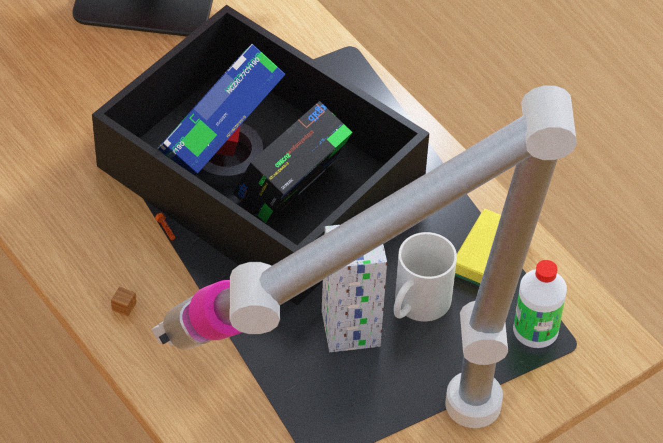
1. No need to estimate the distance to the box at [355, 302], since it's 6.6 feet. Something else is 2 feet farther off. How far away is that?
8.6 feet
